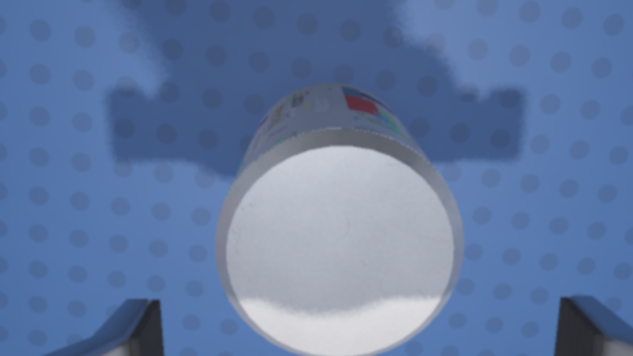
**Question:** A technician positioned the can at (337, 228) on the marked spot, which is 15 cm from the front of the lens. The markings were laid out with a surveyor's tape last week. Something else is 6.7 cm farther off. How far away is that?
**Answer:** 21.7 cm.

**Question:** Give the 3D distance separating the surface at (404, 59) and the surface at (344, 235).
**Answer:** Approximately 10.9 cm.

